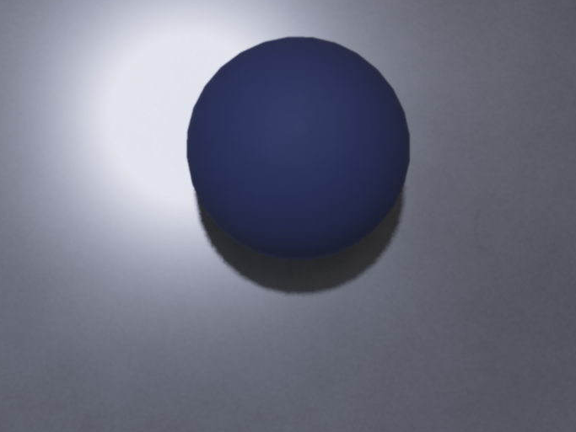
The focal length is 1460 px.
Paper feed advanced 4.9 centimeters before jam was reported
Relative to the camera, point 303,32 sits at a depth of 28.3 centimeters.
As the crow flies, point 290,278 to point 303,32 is 4.8 centimeters.
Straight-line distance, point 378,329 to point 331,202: 4.2 centimeters.
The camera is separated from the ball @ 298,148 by 24 centimeters.
